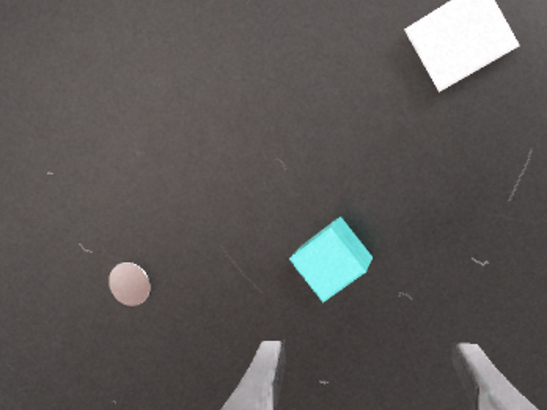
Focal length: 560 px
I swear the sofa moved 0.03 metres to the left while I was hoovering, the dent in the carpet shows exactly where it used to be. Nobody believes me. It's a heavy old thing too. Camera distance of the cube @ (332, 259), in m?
The camera is separated from the cube @ (332, 259) by 0.245 metres.
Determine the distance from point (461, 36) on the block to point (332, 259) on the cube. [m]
Taking depth into account, point (461, 36) on the block and point (332, 259) on the cube are 0.108 metres apart.
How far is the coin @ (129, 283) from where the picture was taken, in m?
The distance from the camera to the coin @ (129, 283) is 0.308 metres.
